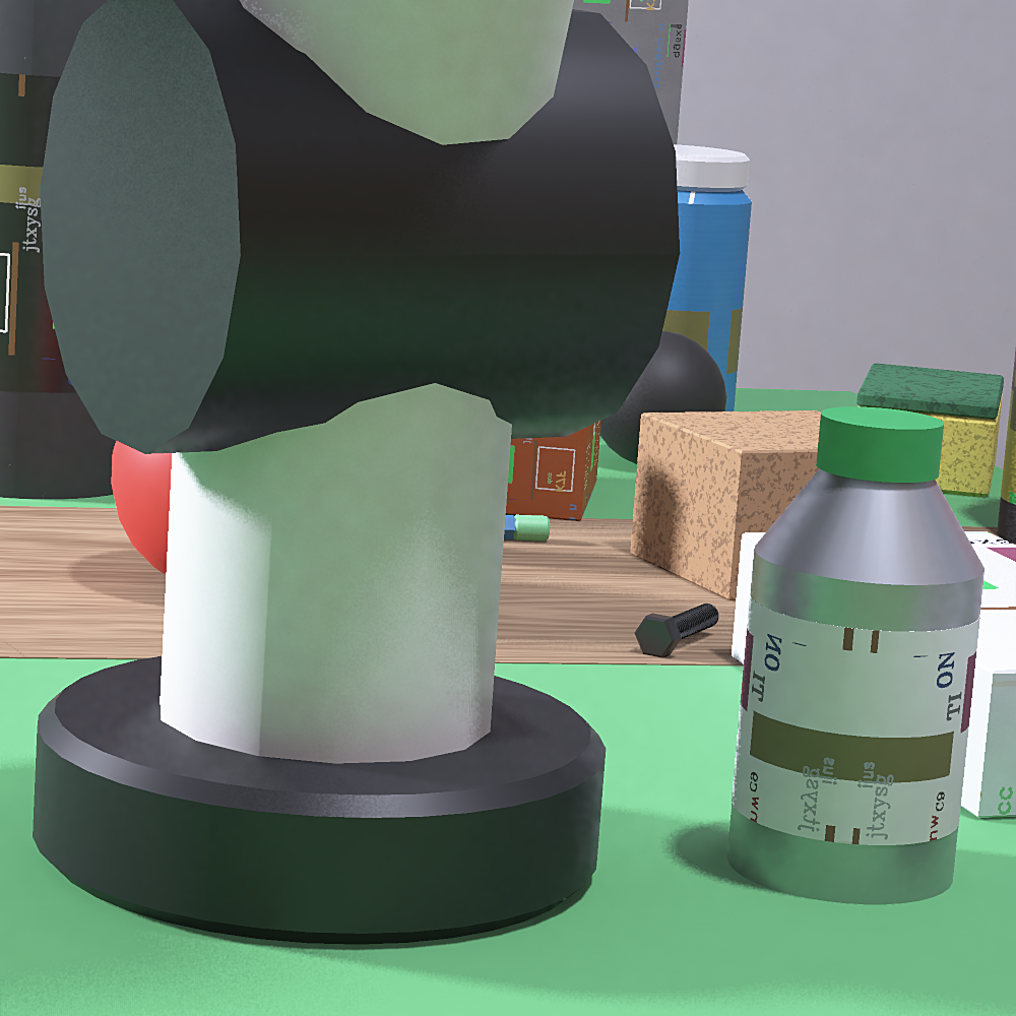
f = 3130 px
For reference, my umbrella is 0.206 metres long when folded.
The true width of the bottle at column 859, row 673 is 0.056 metres.
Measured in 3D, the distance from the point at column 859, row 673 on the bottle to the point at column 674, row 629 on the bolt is 0.238 metres.
